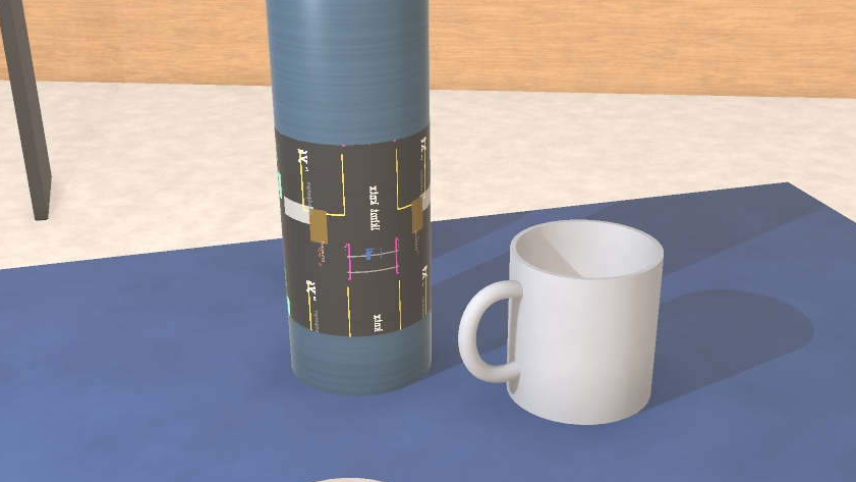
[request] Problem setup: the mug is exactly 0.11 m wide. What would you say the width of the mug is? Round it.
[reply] 0.11 m
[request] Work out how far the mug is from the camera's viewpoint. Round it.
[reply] 0.61 m
